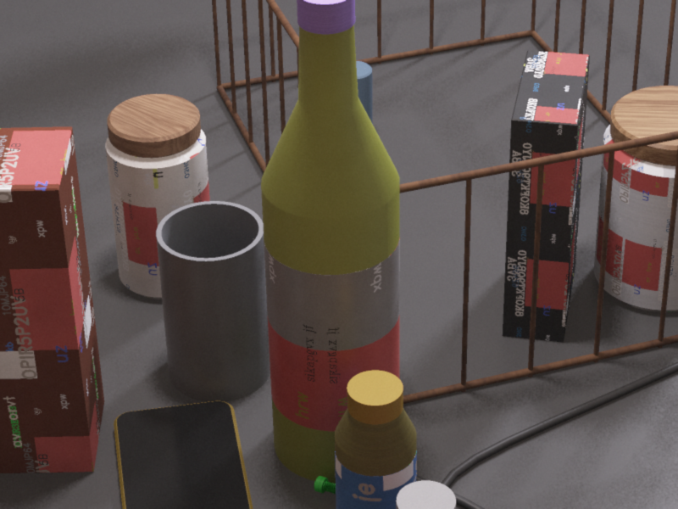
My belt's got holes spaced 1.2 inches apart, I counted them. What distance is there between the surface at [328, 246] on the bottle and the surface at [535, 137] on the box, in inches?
approx. 7.3 inches

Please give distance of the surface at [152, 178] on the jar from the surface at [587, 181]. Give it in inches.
approx. 13.7 inches

